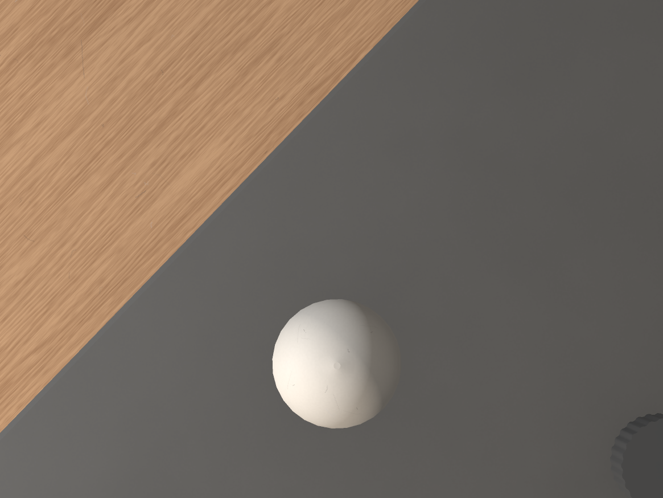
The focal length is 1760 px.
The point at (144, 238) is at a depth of 54.7 in.
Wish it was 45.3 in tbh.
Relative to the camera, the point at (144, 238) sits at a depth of 54.7 in.
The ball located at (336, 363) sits 22.1 in from the camera.
